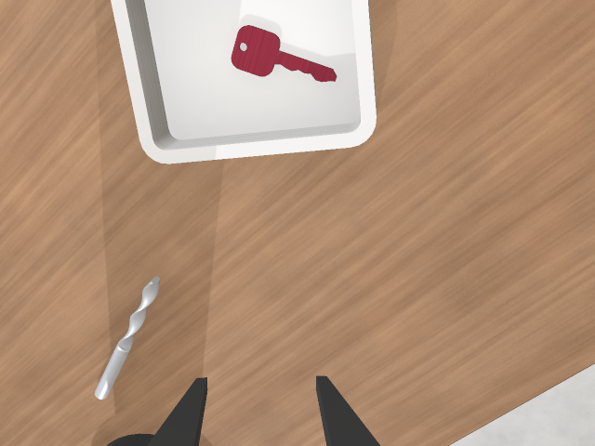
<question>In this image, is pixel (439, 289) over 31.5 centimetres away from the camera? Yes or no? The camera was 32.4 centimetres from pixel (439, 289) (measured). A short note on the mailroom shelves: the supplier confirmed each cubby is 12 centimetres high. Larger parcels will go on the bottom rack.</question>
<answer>Yes.</answer>
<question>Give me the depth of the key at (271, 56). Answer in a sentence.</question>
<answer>The key at (271, 56) has a depth from the camera of 28.6 centimetres.</answer>
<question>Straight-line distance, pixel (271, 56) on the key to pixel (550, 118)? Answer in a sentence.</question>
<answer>Pixel (271, 56) on the key and pixel (550, 118) are 13.6 centimetres apart.</answer>
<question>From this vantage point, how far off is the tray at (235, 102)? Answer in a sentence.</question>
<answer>Relative to the camera, the tray at (235, 102) sits at a depth of 30 centimetres.</answer>
